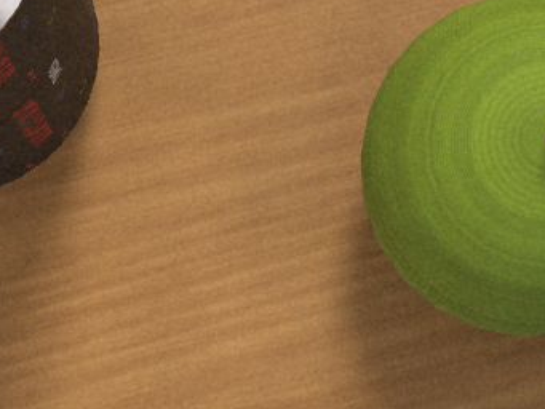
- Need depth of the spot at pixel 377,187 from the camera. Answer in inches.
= 17
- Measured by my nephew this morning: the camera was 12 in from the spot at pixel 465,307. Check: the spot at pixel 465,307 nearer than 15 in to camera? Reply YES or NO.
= YES
